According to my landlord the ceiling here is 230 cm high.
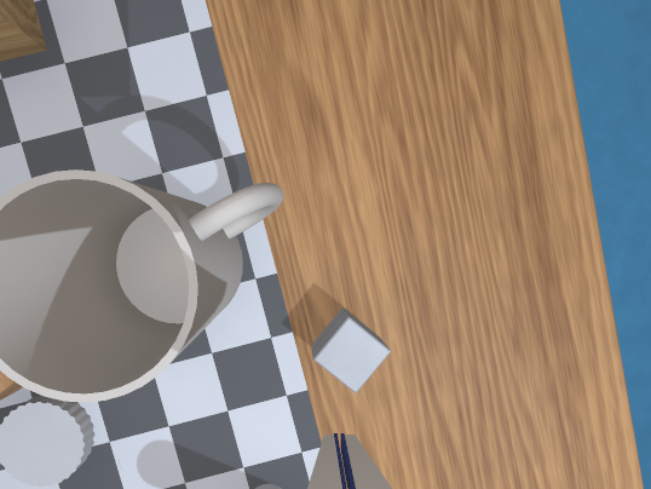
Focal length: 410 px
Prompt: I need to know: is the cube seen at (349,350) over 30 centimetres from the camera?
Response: no

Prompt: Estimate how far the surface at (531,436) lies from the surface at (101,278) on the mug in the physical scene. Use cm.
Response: 28 centimetres

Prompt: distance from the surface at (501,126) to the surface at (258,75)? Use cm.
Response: 15.1 centimetres

